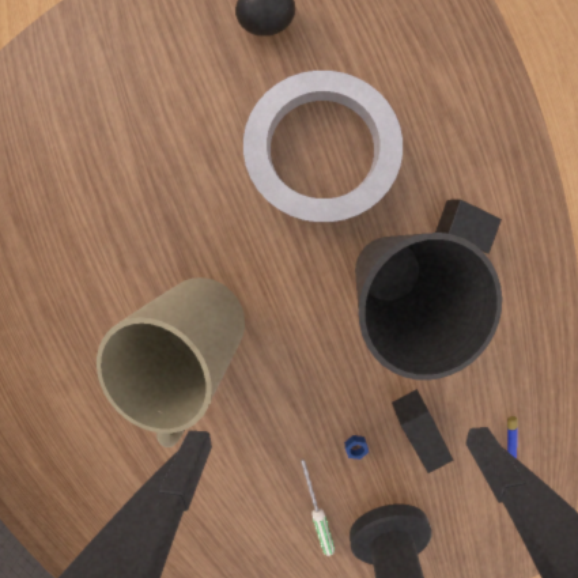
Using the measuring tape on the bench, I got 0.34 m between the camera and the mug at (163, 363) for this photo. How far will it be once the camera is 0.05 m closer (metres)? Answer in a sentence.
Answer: It works out to 0.29 m.
